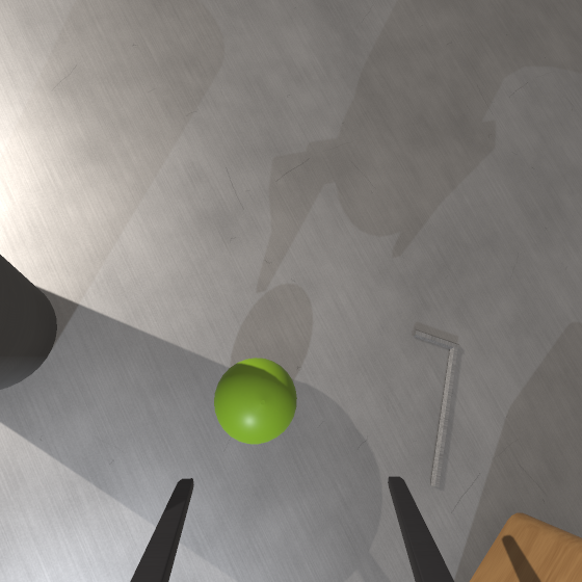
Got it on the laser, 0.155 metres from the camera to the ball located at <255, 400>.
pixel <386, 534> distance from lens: 0.194 metres
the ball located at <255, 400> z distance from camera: 0.155 metres
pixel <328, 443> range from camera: 0.198 metres
